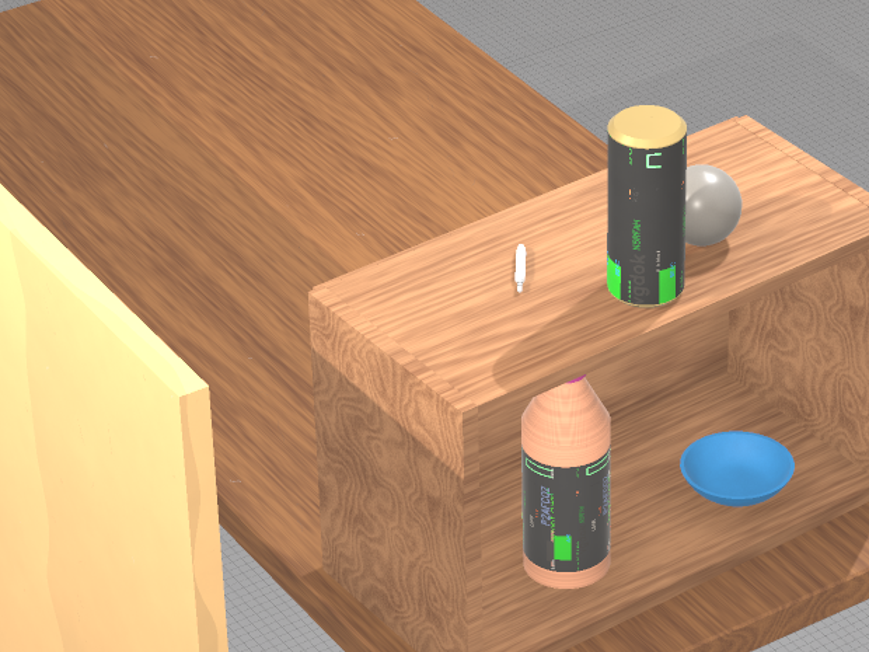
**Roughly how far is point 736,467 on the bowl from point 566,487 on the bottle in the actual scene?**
21 cm

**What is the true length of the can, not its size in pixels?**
About 14 cm, I think.

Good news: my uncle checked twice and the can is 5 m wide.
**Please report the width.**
5 m can't be right. It looks like about 5 cm.

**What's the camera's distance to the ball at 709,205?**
The depth is 245 cm.

